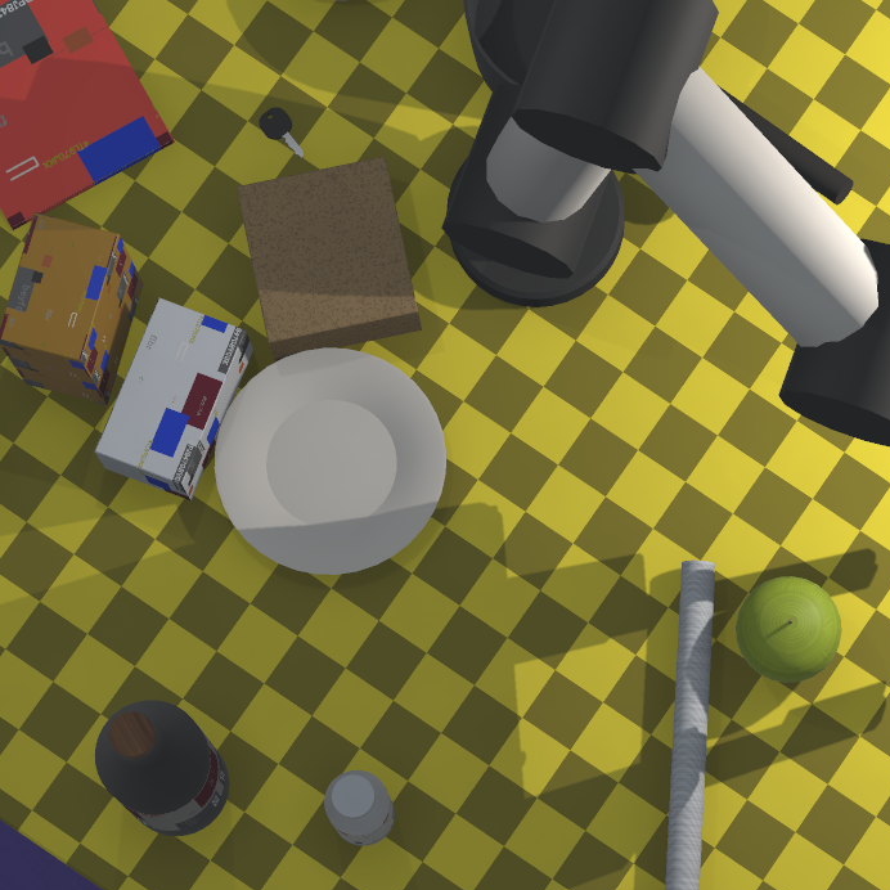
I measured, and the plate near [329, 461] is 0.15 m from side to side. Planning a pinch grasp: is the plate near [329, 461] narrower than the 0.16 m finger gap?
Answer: yes
